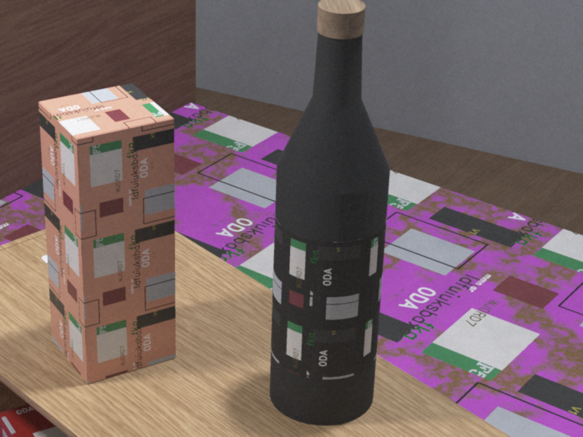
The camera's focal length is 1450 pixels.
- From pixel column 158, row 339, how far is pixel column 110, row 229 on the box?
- From pixel column 110, row 229 on the box to pixel column 158, row 339 it is 10.9 cm.
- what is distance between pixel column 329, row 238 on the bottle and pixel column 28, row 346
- As the crow flies, pixel column 329, row 238 on the bottle to pixel column 28, row 346 is 28.2 cm.
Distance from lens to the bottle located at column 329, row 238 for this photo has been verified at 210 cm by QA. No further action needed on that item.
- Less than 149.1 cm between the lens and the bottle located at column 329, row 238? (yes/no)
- no
